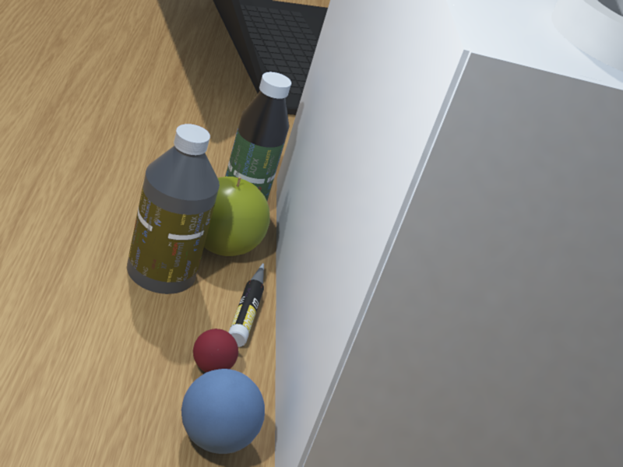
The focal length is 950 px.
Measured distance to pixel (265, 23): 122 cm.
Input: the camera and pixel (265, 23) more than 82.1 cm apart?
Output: yes
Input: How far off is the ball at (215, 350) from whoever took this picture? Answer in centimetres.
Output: about 69.2 cm
